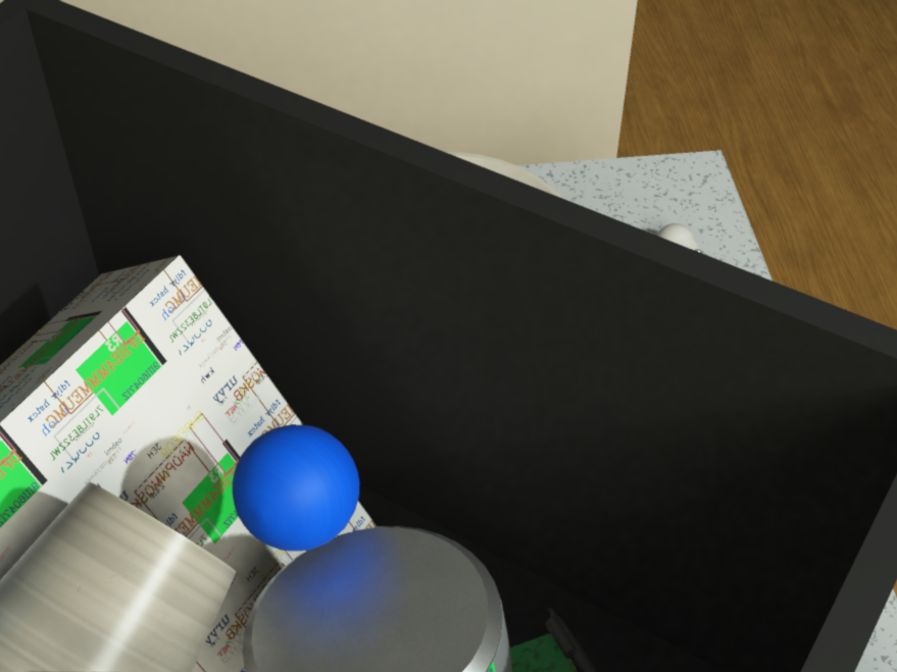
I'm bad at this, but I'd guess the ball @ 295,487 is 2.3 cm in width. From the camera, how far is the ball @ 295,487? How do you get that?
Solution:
Actual size: about 4.2 cm
Edge pixels: (232, 487), (358, 487)
Apparent size = 358 - 232 = 126 px
Focal length: about 1310 px
Depth = focal length * actual size / apparent size = 1310 * 4.2 / 126 = 43.7 cm
